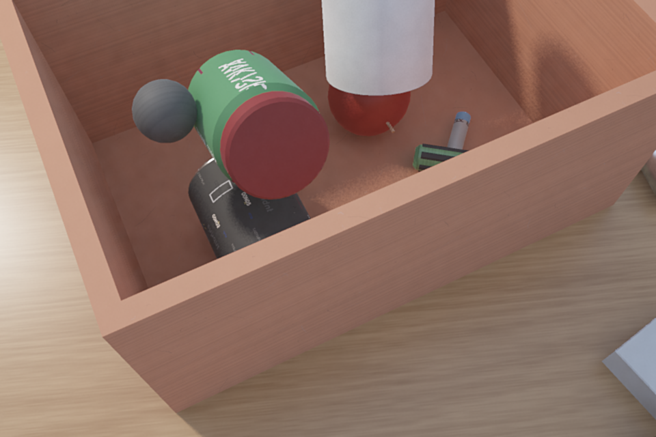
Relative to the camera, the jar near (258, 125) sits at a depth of 374 mm.
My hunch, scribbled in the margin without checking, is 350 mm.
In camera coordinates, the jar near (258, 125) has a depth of 374 mm.
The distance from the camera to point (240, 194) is 457 mm.
